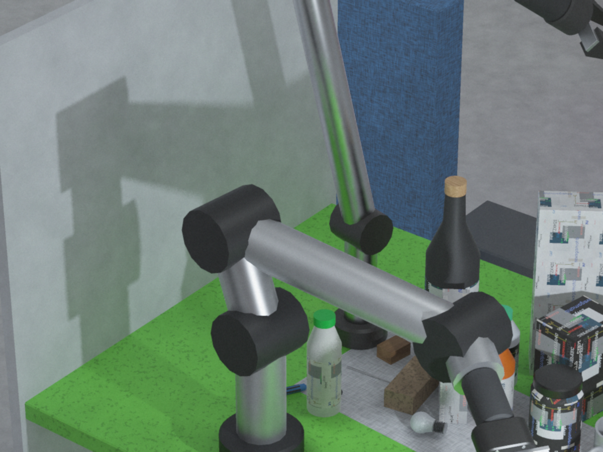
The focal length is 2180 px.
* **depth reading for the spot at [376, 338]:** 3.16 m.
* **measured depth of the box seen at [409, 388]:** 3.03 m.
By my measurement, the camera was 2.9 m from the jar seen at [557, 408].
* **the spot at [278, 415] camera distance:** 2.92 m.
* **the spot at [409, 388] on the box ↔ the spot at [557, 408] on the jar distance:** 0.25 m.
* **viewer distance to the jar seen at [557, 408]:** 2.9 m.
